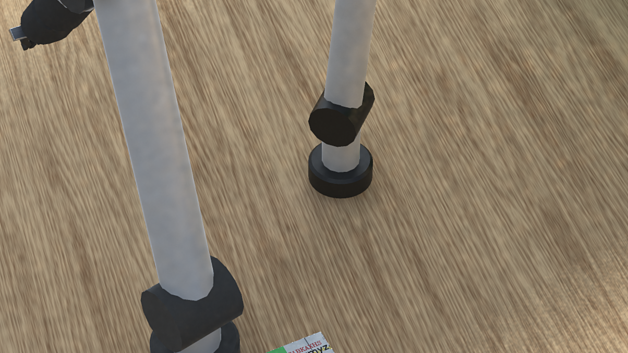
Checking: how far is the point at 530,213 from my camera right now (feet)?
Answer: 7.7 ft
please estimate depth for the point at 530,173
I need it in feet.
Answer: 7.9 ft
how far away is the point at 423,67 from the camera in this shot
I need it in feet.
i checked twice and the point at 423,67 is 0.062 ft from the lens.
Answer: Roughly 8.3 ft. The 0.062 ft figure must have the wrong number or unit.
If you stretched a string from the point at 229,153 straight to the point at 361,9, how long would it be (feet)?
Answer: 1.2 ft
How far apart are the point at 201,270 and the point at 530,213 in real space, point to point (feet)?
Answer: 1.7 ft
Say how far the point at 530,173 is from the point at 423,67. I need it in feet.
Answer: 0.8 ft
